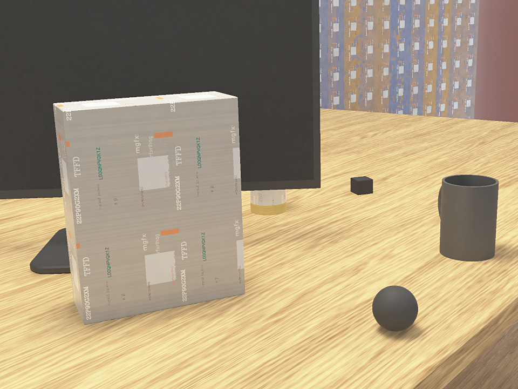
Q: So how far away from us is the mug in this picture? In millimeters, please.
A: About 823 mm
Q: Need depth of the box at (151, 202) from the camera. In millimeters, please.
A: About 694 mm
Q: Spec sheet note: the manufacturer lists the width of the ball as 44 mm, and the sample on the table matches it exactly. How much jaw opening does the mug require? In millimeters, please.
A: About 70 mm
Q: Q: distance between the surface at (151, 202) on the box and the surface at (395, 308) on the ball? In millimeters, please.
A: About 274 mm
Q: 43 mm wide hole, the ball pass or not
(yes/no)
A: No
